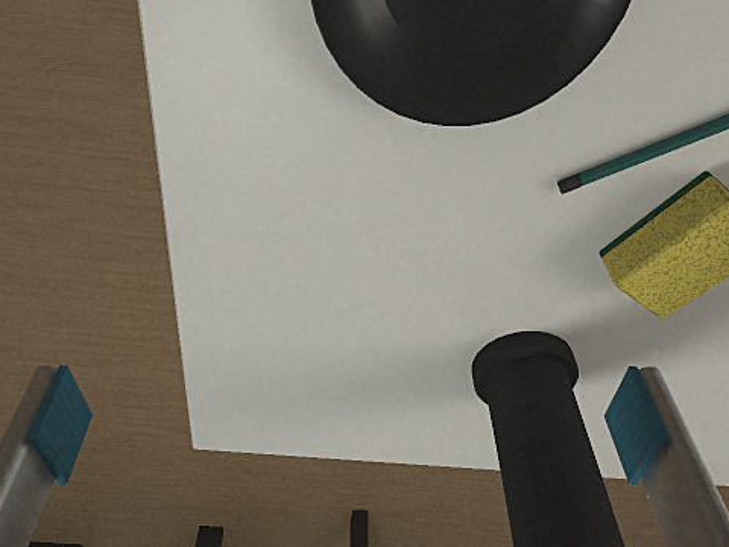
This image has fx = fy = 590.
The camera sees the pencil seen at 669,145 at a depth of 38.1 centimetres.
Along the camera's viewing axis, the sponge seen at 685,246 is 39.6 centimetres out.
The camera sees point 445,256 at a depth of 45.1 centimetres.
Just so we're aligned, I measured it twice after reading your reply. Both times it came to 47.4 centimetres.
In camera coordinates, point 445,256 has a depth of 47.4 centimetres.
